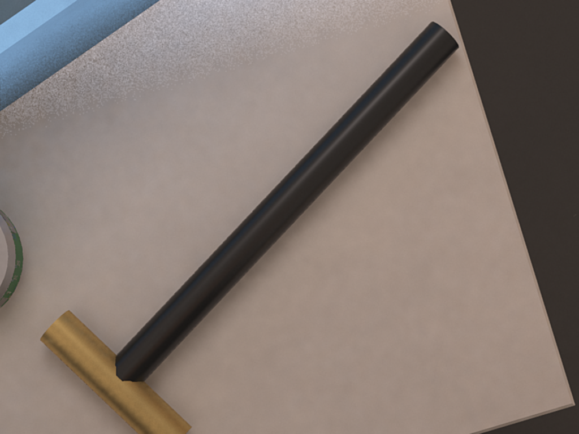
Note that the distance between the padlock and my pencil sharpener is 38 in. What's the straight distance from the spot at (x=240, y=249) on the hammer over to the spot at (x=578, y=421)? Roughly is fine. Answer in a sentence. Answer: Taking depth into account, the spot at (x=240, y=249) on the hammer and the spot at (x=578, y=421) are 29 in apart.
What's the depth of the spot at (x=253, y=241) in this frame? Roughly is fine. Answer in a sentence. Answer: The z-distance from the camera to the spot at (x=253, y=241) is 38 in.
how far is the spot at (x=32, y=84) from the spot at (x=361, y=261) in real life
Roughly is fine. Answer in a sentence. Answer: Measured point to point, the spot at (x=361, y=261) and the spot at (x=32, y=84) are 10 in apart.
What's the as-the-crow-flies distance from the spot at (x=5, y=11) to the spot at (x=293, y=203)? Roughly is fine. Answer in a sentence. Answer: The direct distance between the spot at (x=5, y=11) and the spot at (x=293, y=203) works out to 9 in.
